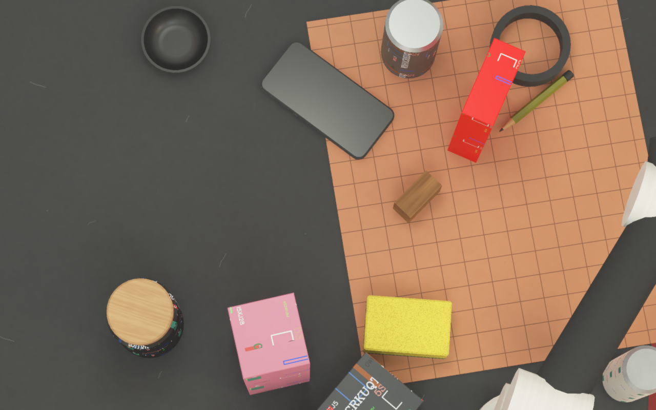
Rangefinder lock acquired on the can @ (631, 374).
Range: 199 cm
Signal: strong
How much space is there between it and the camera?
199 cm
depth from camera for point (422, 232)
216 cm
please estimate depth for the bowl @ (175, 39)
220 cm
